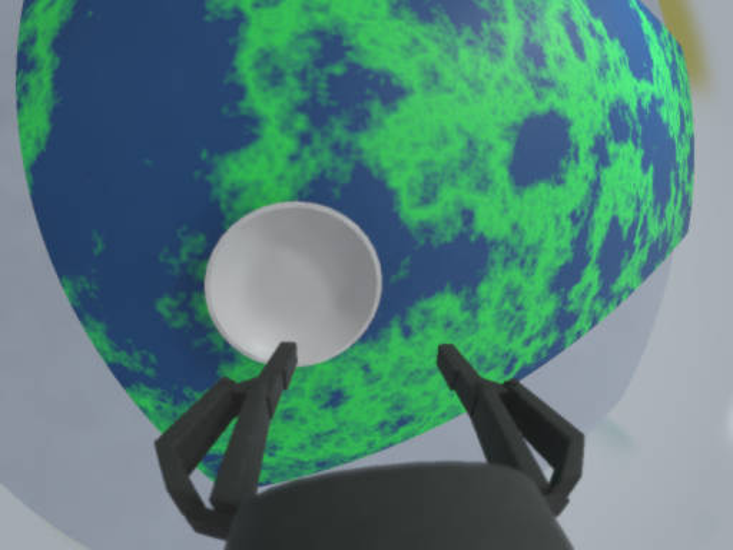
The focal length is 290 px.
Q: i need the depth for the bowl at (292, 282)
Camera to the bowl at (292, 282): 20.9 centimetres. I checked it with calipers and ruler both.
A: 20.9 centimetres
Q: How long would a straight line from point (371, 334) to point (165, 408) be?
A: 22.1 centimetres
